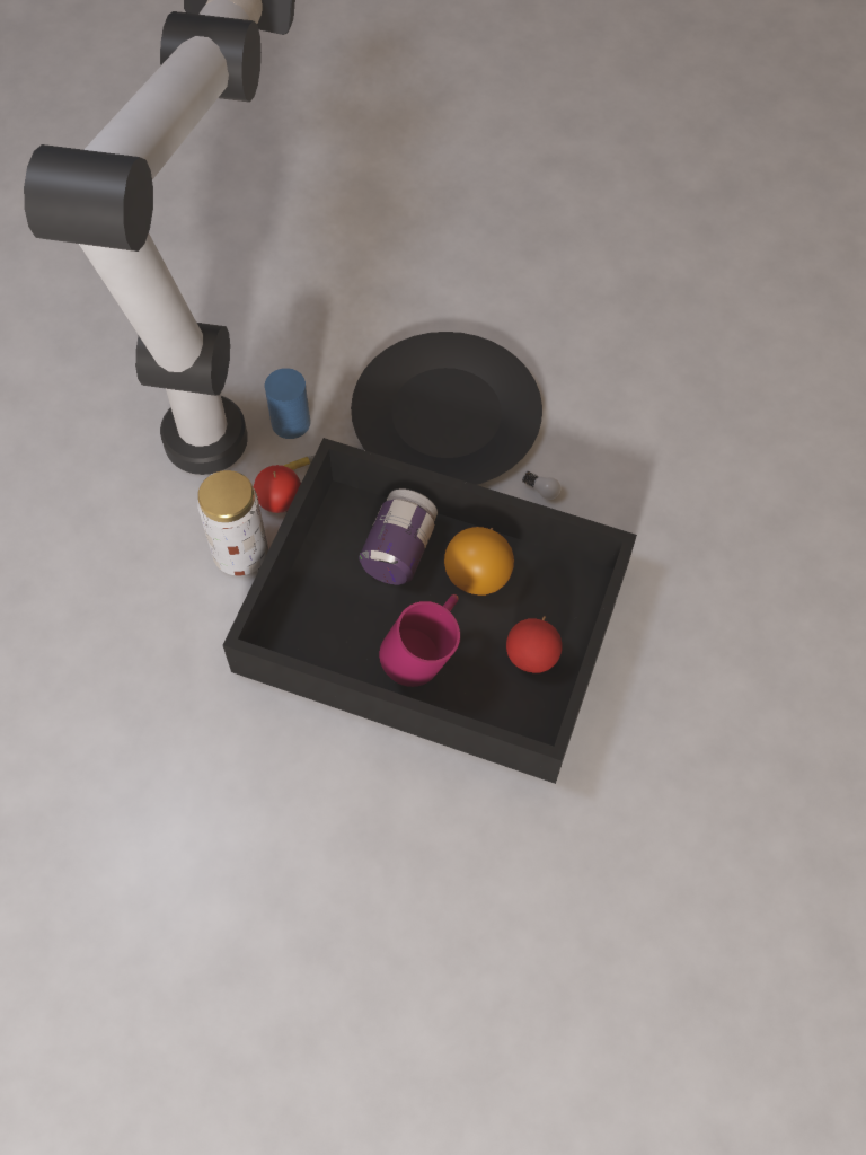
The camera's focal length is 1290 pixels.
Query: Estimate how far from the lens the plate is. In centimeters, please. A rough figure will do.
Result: Approximately 169 cm.
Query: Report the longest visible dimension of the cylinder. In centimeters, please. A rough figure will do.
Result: Approximately 9 cm.
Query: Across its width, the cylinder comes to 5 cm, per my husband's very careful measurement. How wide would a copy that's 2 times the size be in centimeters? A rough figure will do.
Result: 10 cm.
